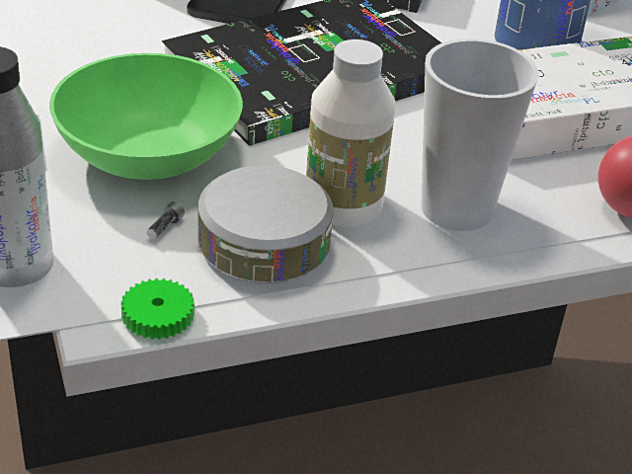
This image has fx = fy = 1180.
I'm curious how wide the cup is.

Something like 6 cm.

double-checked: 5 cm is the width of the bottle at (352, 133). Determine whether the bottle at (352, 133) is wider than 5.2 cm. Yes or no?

no

